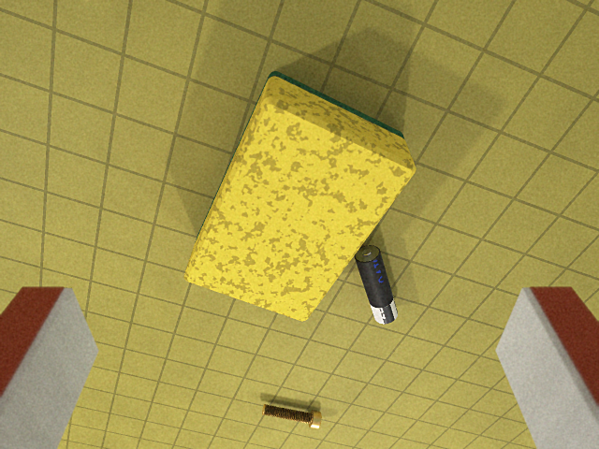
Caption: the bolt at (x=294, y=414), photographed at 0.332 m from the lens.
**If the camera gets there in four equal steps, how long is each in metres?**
Going by the figure you gave, it's 0.083 m.

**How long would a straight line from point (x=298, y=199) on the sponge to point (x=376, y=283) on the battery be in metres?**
Between point (x=298, y=199) on the sponge and point (x=376, y=283) on the battery, the distance is 0.081 m.

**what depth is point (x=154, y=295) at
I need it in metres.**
Seen from the camera, point (x=154, y=295) lies at a depth of 0.273 m.

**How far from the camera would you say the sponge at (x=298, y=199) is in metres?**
Measured from the camera, the sponge at (x=298, y=199) is 0.19 m away.

